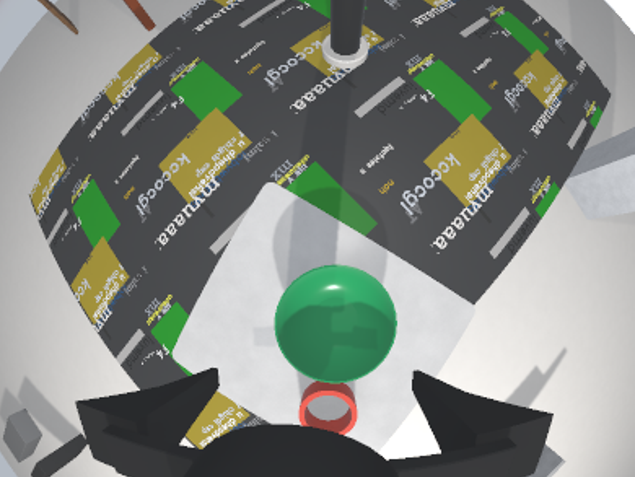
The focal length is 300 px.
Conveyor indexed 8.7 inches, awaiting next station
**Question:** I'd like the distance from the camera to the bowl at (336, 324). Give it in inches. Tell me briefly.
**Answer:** The distance between the lens and the bowl at (336, 324) is 18.1 inches.

